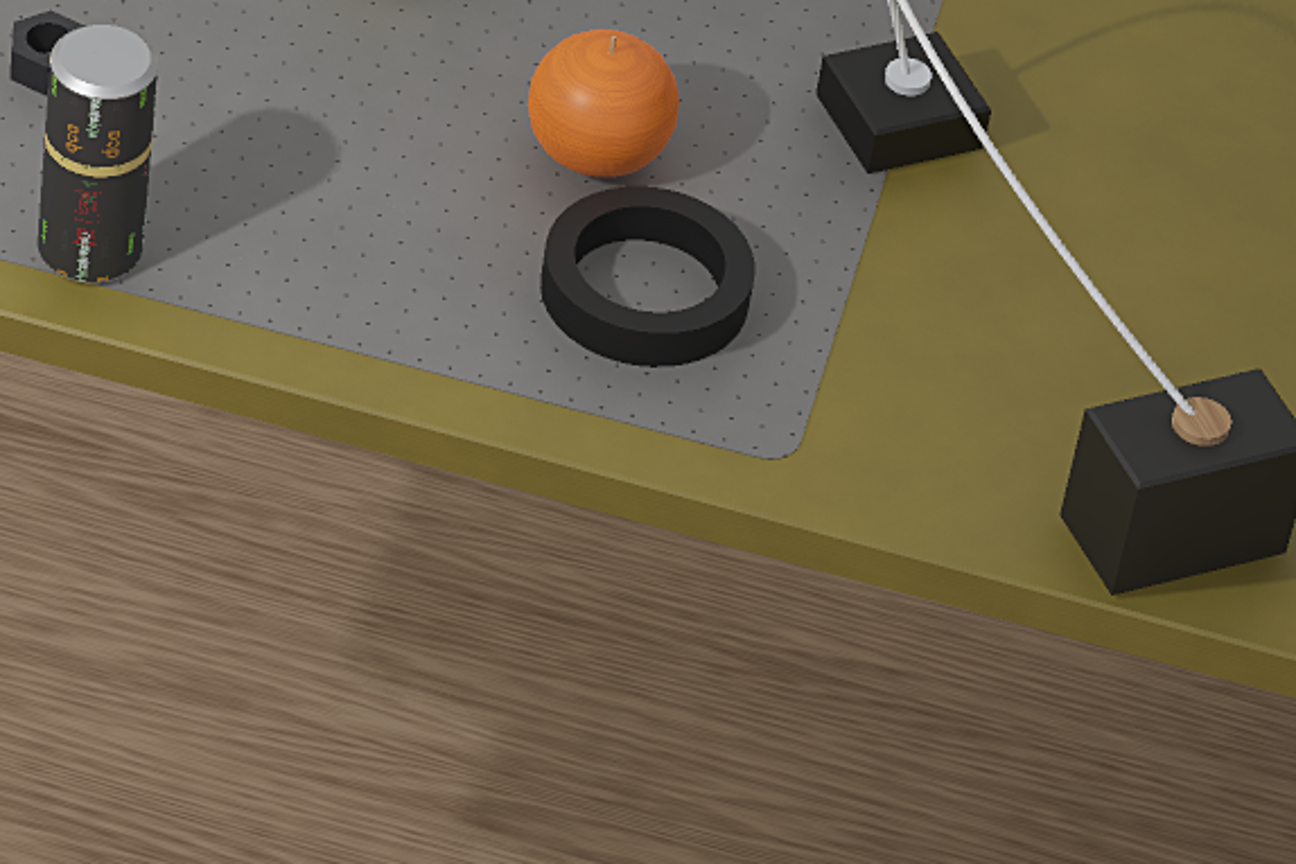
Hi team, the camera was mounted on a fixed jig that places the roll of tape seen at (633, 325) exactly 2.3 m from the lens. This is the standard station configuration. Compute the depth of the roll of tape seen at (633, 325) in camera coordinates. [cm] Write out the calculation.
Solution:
Distance from the camera ≈ 230.0 cm (as stated)
No estimate is needed, so the answer is 230.0 cm.
